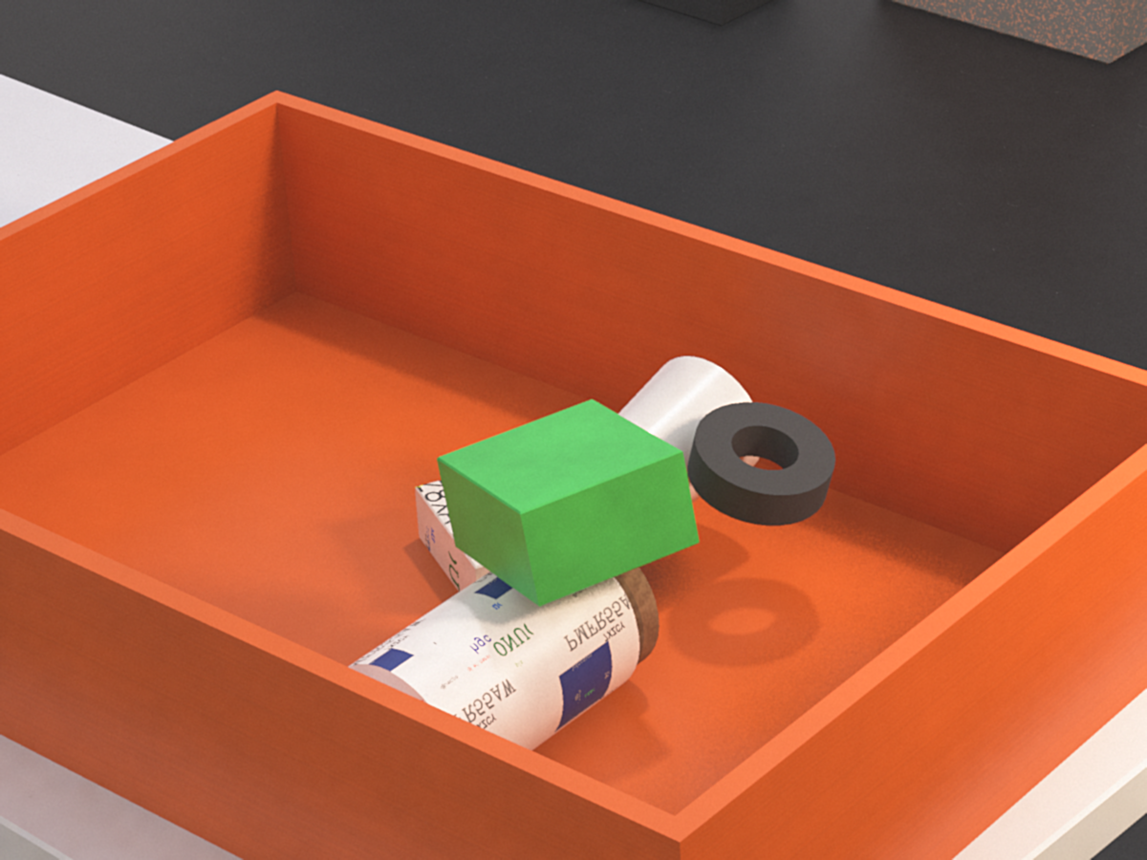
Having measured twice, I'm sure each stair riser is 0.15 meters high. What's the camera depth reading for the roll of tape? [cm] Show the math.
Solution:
True size ≈ 6.5 cm
Edges: (692, 447), (829, 481)
Size in the image = sqrt((829 - 692)^2 + (481 - 447)^2) = 141 px
Focal length ≈ 3280 px
Depth = focal length * true size / size in the image = 3280 * 6.5 / 141 = 151.2 cm
